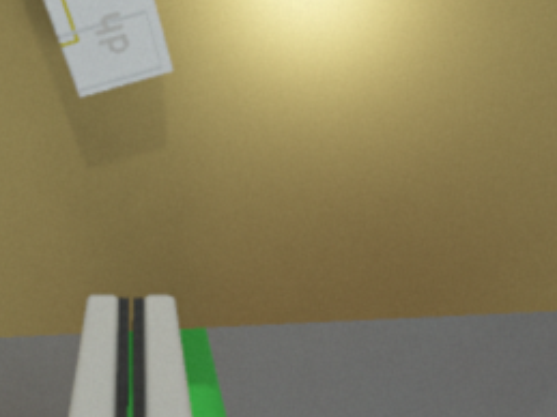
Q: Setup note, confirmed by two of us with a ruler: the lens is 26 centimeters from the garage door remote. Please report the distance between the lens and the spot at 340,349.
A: 161.7 centimeters
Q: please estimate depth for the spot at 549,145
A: 39.7 centimeters
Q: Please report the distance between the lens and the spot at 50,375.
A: 145.4 centimeters
